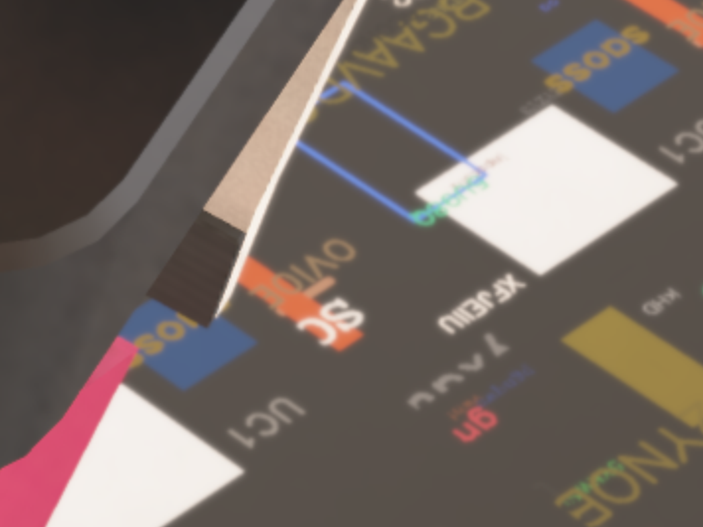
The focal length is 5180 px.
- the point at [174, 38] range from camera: 45 centimetres
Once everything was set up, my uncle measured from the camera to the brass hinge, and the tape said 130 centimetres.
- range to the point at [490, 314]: 225.3 centimetres
